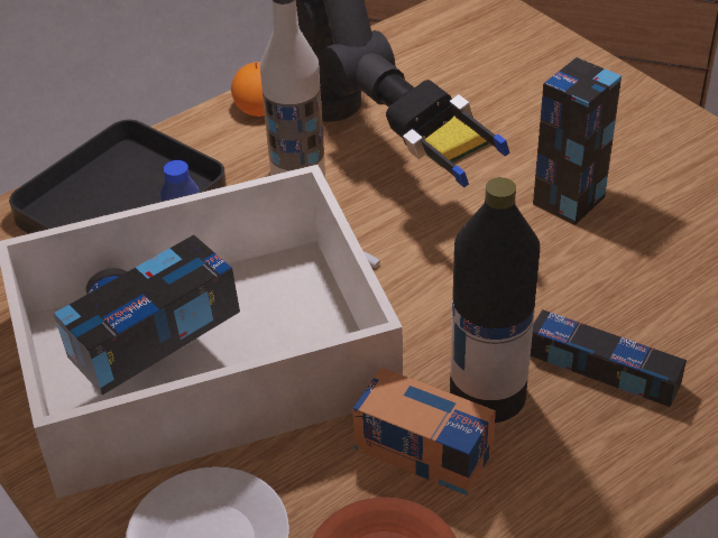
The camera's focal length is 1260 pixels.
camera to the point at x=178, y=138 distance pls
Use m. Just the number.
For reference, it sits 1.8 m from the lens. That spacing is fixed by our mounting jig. 1.8
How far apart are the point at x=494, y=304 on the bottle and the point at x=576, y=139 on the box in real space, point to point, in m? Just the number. 0.36
